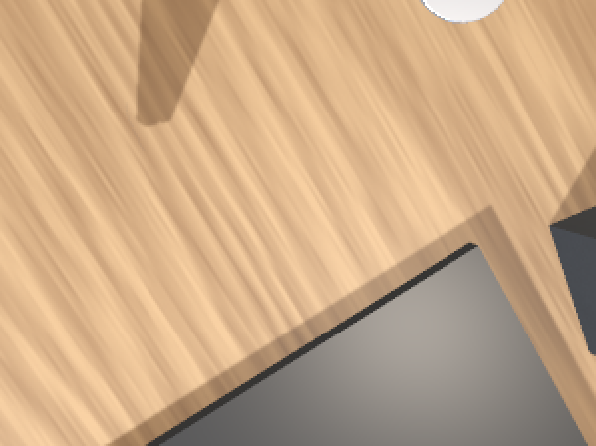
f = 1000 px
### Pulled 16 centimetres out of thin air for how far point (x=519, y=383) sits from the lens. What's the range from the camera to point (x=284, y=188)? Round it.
21 centimetres

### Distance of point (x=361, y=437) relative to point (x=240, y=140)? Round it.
7 centimetres

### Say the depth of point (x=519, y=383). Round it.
22 centimetres

